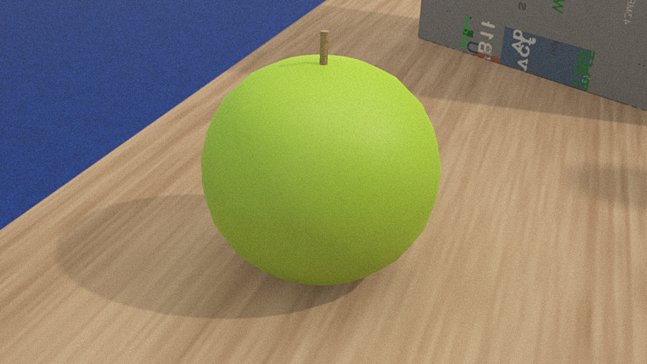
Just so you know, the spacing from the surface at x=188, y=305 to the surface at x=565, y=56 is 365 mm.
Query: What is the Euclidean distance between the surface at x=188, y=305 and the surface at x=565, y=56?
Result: 365 mm
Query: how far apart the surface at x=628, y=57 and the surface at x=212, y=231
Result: 321 mm
